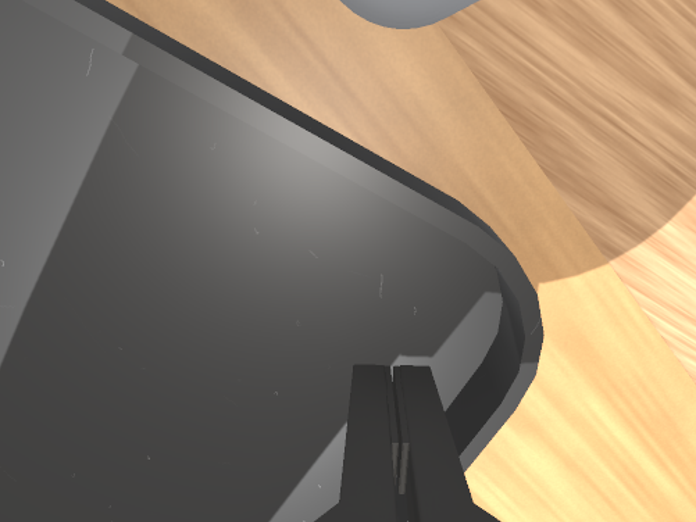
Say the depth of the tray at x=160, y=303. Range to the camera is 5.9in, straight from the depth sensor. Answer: 5.9in
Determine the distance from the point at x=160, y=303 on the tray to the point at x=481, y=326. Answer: 3.8in
